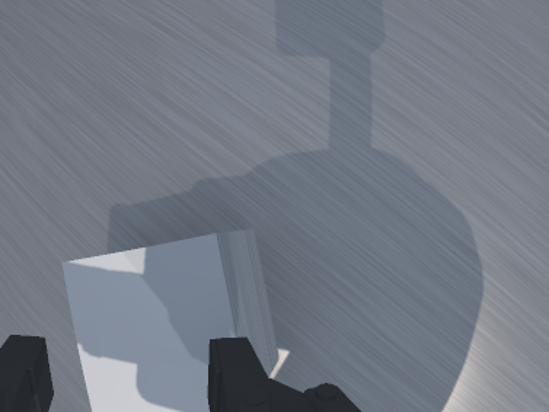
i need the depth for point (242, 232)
6.3 in
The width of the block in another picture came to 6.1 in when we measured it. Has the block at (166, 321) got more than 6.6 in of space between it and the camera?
No
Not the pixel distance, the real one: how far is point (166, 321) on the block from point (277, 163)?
3 in
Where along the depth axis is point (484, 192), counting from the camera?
6.5 in
